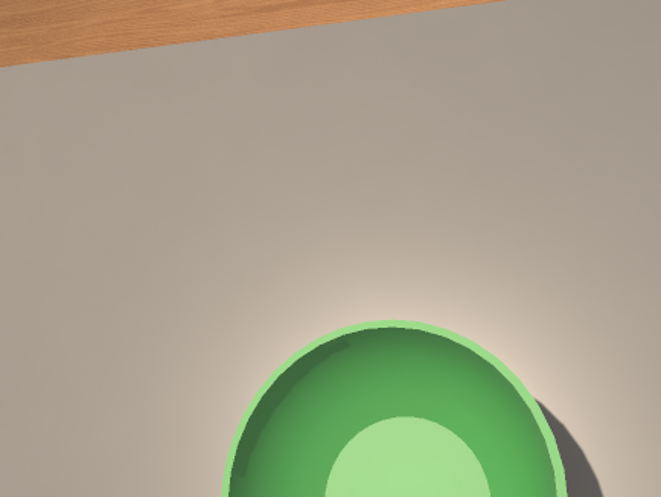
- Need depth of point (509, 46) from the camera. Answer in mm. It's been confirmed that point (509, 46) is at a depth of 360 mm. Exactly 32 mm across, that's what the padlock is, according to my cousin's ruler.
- From what you told me, 360 mm.
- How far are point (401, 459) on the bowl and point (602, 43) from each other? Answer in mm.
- 219 mm
